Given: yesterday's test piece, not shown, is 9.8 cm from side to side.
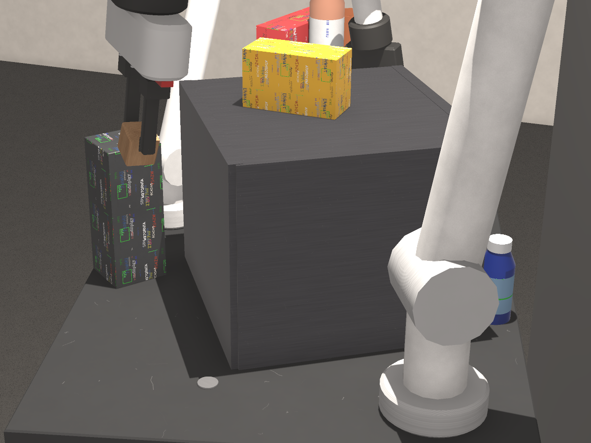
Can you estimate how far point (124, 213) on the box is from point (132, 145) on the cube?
43.7 cm.
